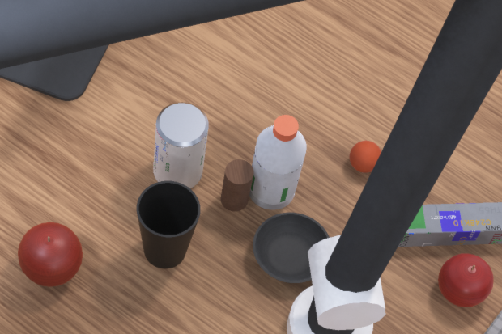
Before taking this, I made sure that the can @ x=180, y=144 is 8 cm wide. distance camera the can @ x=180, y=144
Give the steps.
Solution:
True size ≈ 8.0 cm (from the question)
Endpoints: (154, 140), (205, 147)
Size in the image = √((205 − 154)² + (147 − 140)²) = 51 px
Focal length ≈ 1300 px
Depth = focal length × true size / size in the image = 1300 × 8.0 / 51 = 203.9 cm
